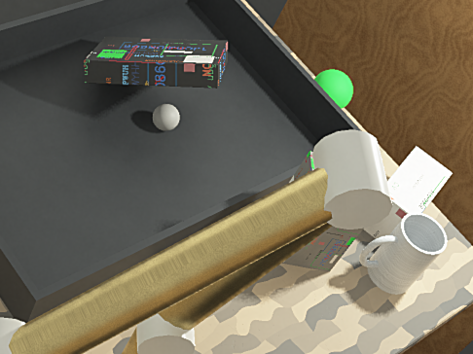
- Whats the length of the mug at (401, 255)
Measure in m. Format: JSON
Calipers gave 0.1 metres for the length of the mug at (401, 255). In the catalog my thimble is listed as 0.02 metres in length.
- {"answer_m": 0.1}
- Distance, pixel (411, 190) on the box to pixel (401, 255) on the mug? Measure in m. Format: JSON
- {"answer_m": 0.1}
